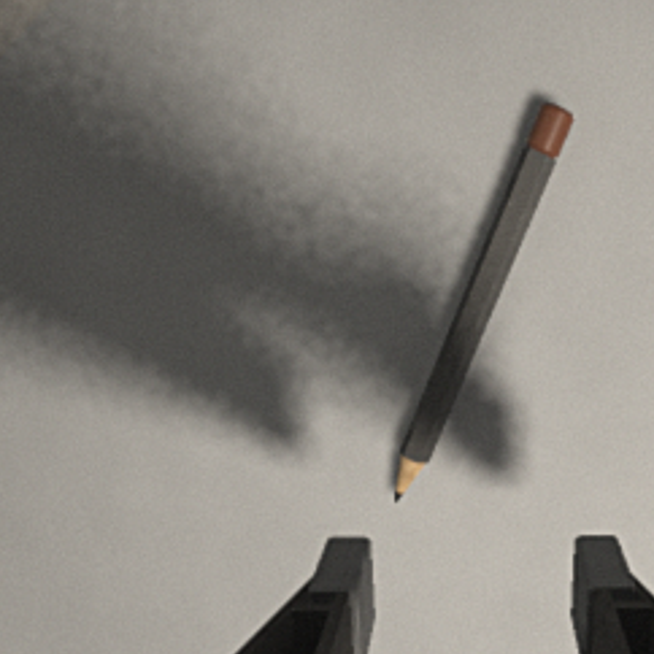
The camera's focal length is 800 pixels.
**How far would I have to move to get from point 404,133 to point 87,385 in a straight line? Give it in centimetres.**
11.7

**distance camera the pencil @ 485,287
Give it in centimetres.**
20

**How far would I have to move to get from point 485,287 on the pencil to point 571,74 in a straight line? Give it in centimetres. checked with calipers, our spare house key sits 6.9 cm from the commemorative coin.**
5.3

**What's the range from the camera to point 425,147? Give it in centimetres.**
21.1

